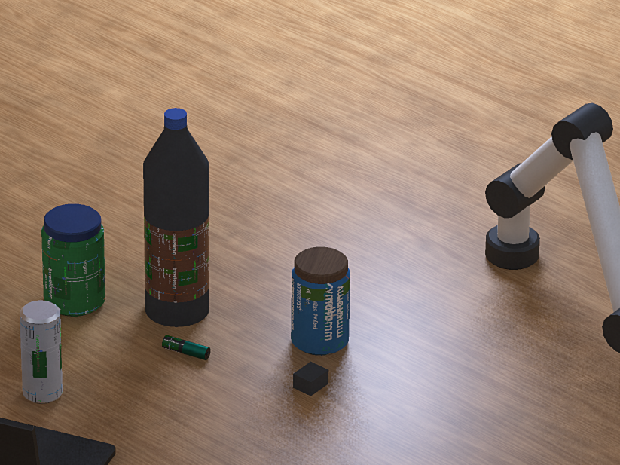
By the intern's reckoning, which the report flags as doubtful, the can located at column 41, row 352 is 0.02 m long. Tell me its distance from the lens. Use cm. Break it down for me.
Real size ≈ 14.1 cm
Opposite edges: (39, 300), (43, 403)
Size in the image = sqrt((43 - 39)^2 + (403 - 300)^2) = 103 px
Focal length ≈ 3700 px
Depth = focal length * real size / size in the image = 3700 * 14.1 / 103 = 506.5 cm
